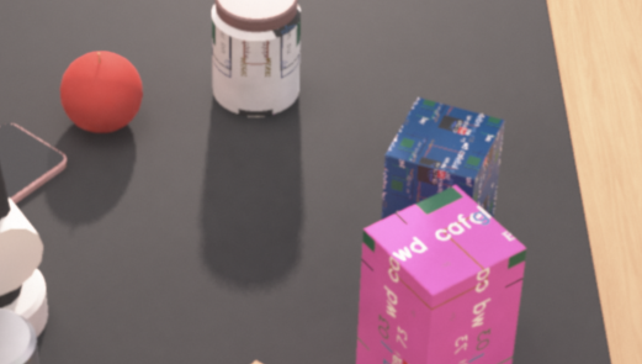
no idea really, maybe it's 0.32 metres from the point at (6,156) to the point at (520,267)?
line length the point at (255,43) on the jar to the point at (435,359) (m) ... 0.42
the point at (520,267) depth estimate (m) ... 1.38
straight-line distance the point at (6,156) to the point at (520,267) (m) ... 0.53
